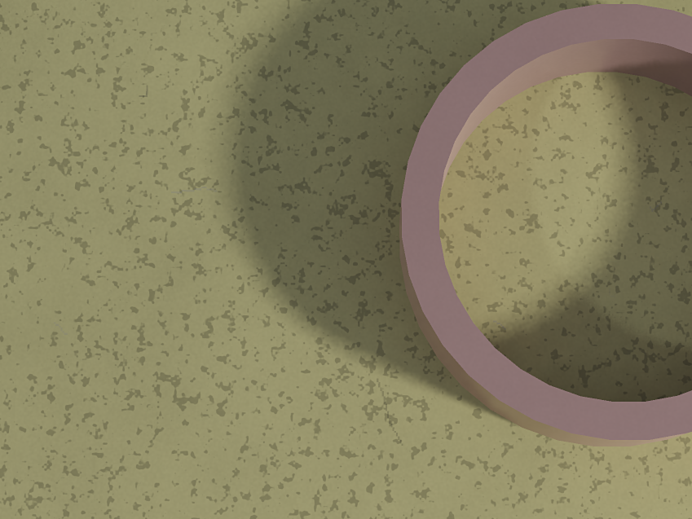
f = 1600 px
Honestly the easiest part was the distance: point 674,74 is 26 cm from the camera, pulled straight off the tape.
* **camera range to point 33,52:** 26.8 cm
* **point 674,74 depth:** 26 cm
